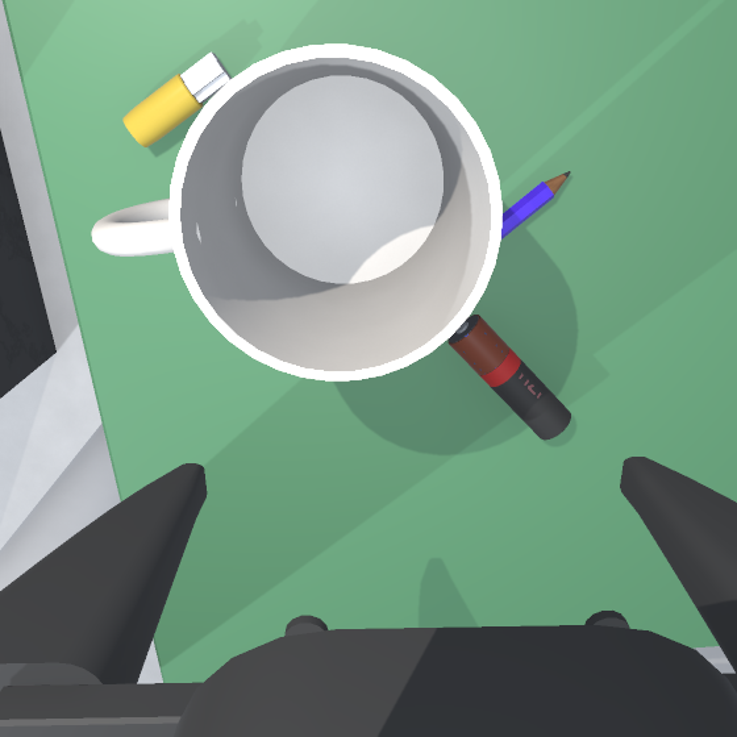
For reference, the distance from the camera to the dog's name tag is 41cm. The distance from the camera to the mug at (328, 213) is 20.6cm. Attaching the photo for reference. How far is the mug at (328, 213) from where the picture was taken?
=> 20.6cm
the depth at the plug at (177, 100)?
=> Around 18.7cm
